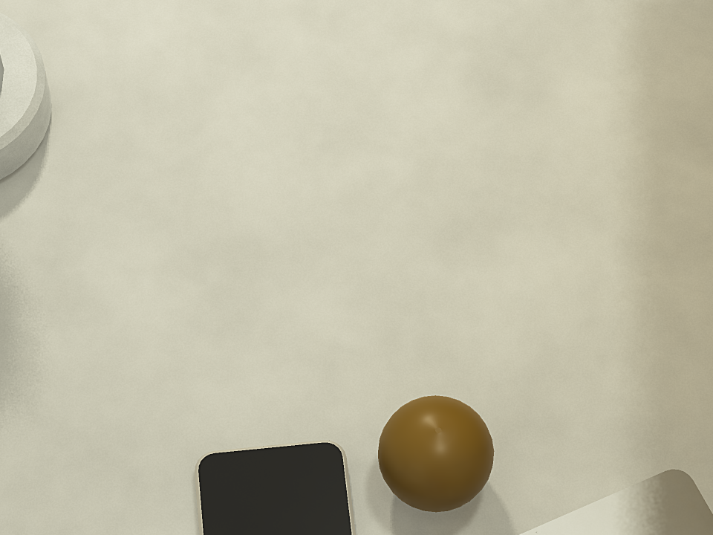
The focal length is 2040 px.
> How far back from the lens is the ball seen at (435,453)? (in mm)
Roughly 972 mm.
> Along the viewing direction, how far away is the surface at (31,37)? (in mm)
Close to 1110 mm.
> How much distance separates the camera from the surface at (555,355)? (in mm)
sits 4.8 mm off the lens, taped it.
Roughly 1057 mm. The 4.8 mm figure must have the wrong number or unit.
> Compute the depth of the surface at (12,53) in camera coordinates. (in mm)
The surface at (12,53) sits about 1100 mm away.
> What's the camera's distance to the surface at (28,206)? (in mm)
Its depth is about 1096 mm.
